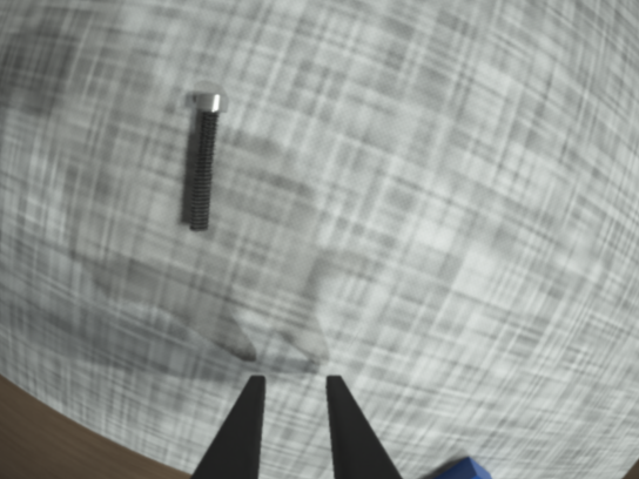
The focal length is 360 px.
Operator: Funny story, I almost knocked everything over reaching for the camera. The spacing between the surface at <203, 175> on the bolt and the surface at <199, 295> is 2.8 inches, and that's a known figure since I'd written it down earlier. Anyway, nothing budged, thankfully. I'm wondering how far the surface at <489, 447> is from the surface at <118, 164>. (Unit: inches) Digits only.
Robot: 13.2
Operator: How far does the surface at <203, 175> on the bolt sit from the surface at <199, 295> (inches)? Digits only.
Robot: 2.8
